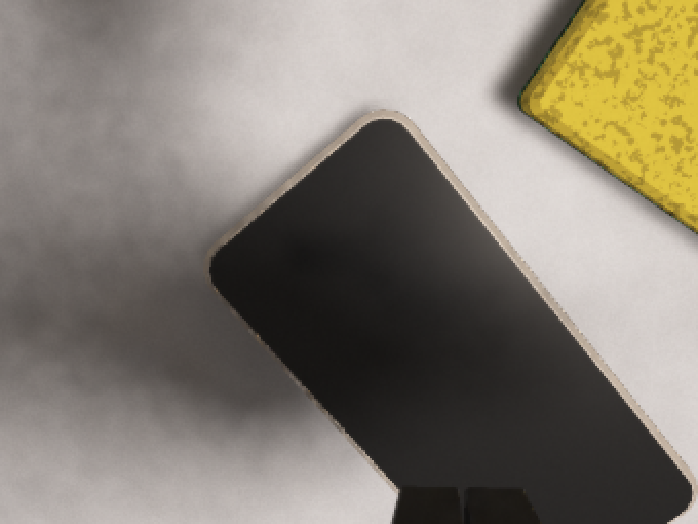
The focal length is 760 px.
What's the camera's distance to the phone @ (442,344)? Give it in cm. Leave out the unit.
19.9
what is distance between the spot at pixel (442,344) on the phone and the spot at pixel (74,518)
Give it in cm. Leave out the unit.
12.3
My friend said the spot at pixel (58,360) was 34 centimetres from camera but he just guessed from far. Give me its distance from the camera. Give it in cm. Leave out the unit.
21.8
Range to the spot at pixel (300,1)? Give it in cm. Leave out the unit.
19.1
